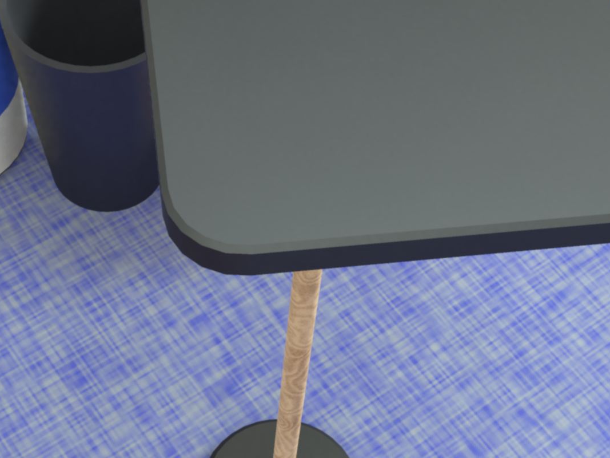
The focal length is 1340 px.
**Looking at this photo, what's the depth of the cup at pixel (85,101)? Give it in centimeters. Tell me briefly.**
In camera coordinates, the cup at pixel (85,101) has a depth of 47.2 centimetres.

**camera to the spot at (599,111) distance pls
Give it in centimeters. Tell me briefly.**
Relative to the camera, the spot at (599,111) sits at a depth of 21.6 centimetres.

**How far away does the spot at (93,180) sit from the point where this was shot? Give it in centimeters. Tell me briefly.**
The distance between the lens and the spot at (93,180) is 52.1 centimetres.

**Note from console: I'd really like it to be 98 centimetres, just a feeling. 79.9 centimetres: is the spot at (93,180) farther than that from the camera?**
no

